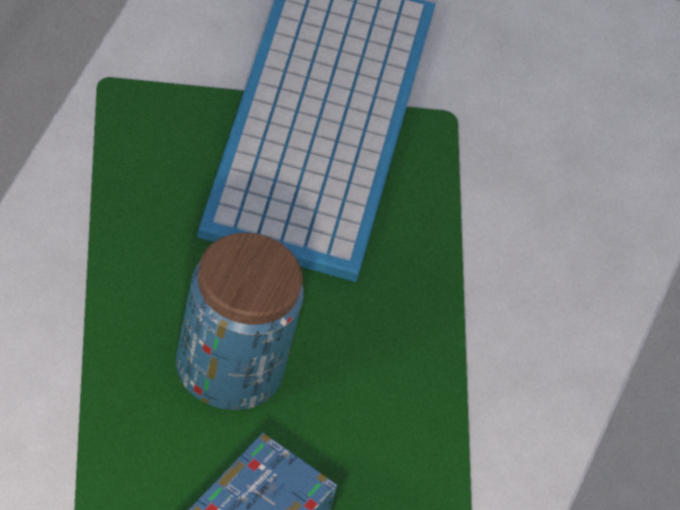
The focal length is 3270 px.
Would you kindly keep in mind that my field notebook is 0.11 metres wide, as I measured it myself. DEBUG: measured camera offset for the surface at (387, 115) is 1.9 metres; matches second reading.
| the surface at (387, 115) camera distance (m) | 1.9 |
